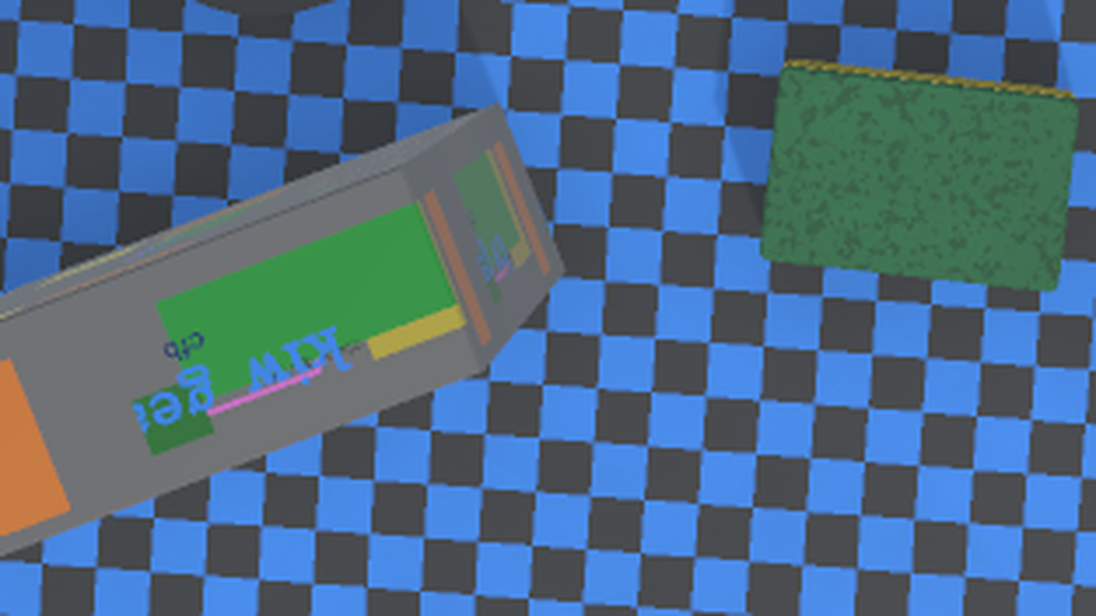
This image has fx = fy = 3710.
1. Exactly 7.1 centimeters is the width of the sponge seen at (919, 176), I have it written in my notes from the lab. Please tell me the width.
7.1 centimeters
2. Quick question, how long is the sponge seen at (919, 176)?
about 10.4 centimeters
